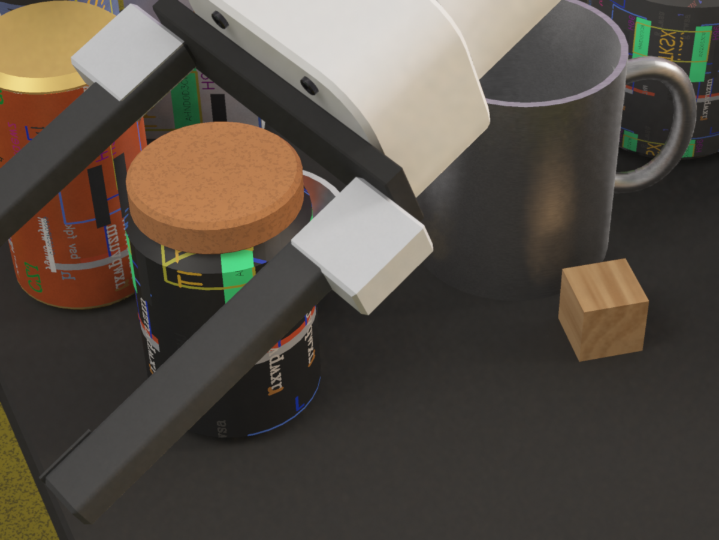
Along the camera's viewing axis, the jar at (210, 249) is 56.1 cm out.
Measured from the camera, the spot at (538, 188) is 64.7 cm away.
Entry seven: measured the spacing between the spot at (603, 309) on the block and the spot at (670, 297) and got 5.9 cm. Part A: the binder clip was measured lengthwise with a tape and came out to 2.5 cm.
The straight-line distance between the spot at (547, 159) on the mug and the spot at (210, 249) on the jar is 15.6 cm.
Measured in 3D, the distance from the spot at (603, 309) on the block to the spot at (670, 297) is 5.9 cm.
